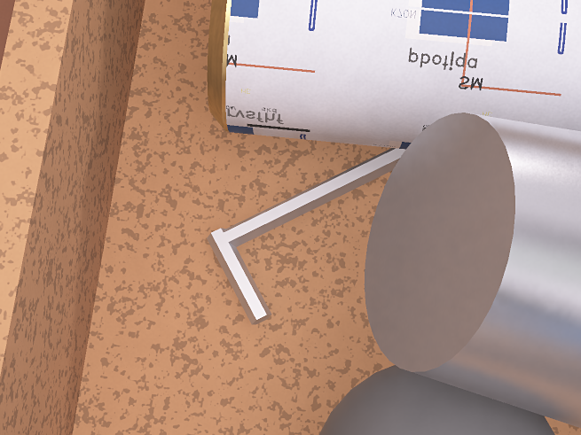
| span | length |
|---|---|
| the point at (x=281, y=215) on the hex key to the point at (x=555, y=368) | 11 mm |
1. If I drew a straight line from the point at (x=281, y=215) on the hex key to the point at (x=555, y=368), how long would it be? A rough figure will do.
It looks closer to 11 cm, so I'd double-check that 11 mm.
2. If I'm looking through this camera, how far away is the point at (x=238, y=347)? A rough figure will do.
27 cm
